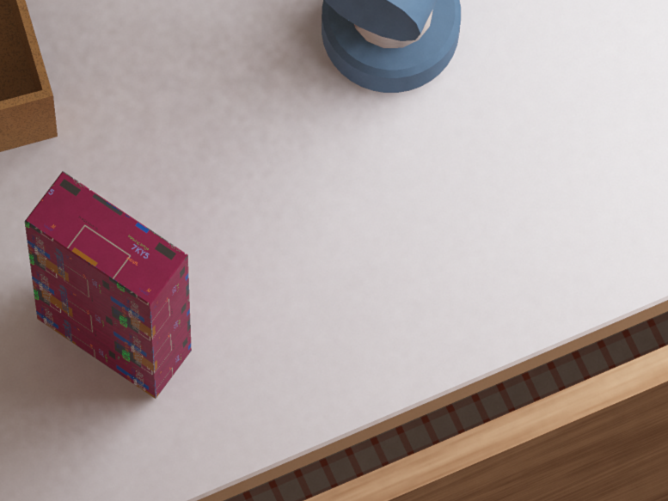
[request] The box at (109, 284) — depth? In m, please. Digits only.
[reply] 2.95
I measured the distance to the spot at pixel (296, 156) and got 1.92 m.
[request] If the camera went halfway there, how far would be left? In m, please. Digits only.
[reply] 0.96
